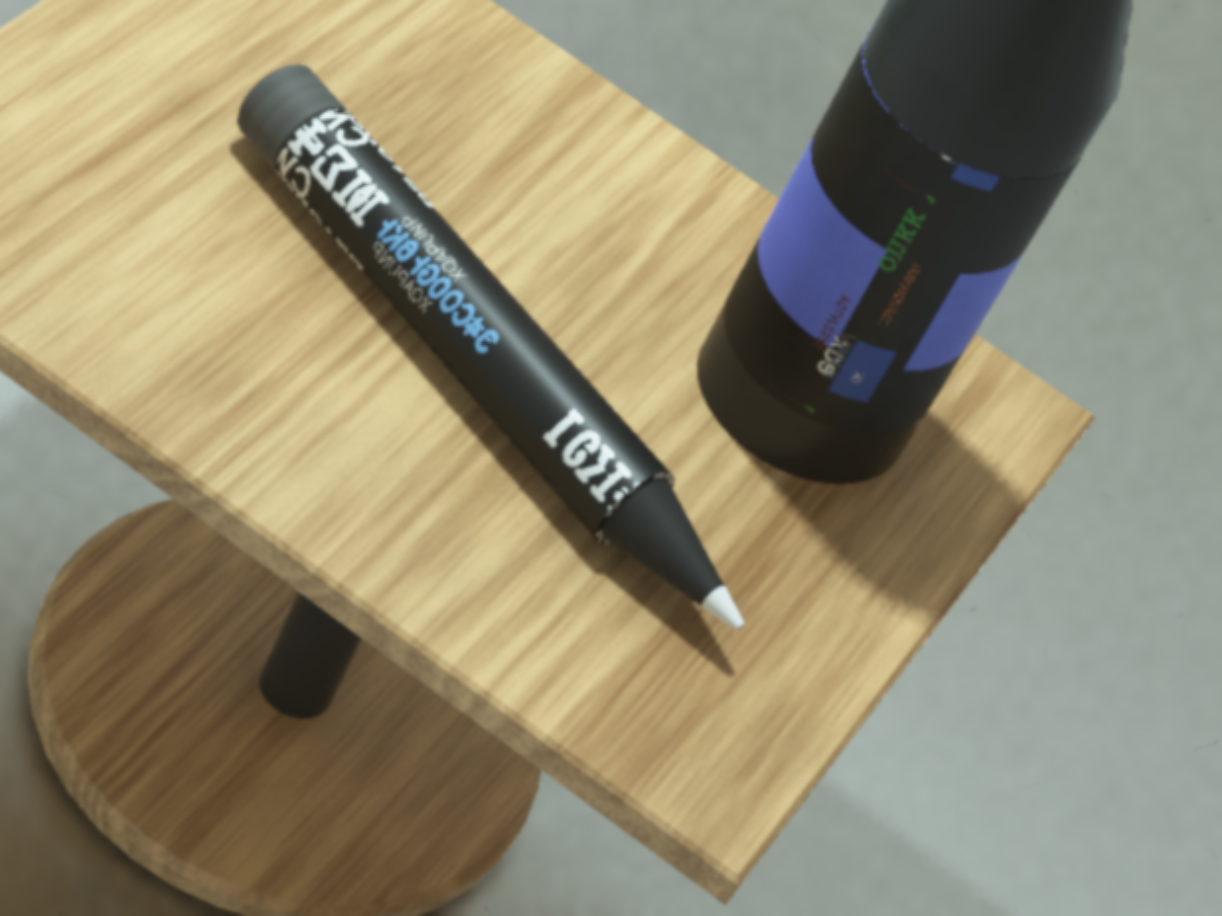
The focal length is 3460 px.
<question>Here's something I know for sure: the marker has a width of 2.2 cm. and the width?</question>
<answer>2.2 cm</answer>
